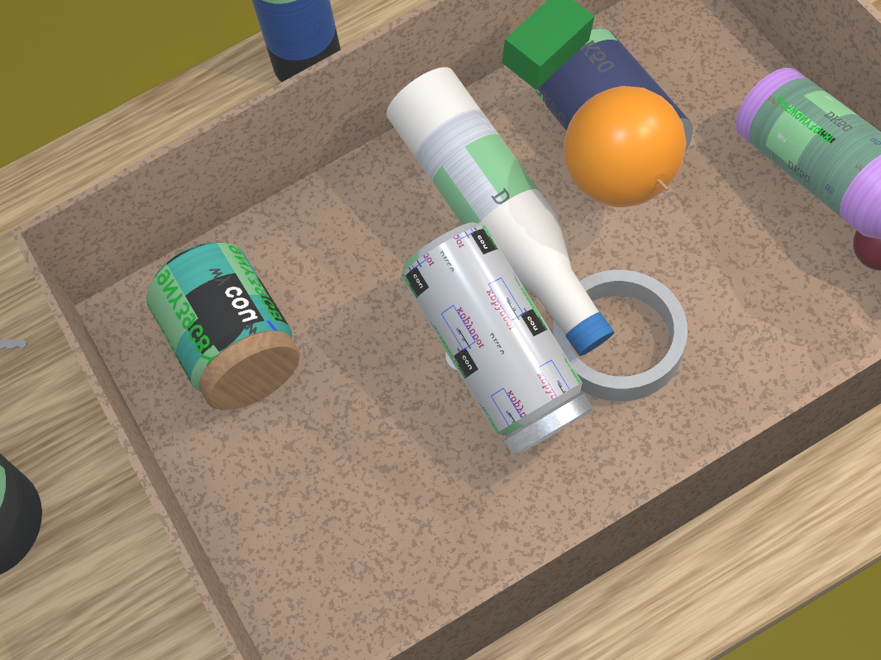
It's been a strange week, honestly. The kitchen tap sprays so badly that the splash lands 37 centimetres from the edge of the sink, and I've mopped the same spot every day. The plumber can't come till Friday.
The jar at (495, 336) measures 7 centimetres across.
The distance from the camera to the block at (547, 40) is 93 centimetres.
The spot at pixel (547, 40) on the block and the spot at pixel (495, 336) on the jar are 23 centimetres apart.
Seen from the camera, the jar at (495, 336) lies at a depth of 85 centimetres.
